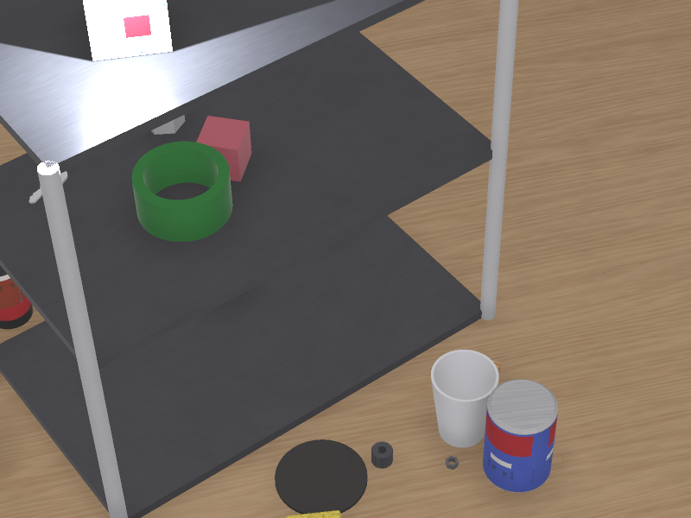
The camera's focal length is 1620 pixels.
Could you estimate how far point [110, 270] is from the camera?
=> 1.62 meters.
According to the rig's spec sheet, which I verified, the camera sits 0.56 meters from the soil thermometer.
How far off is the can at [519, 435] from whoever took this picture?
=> 1.67 meters.
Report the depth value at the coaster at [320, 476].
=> 1.76 meters.
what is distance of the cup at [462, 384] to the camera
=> 1.79 meters.
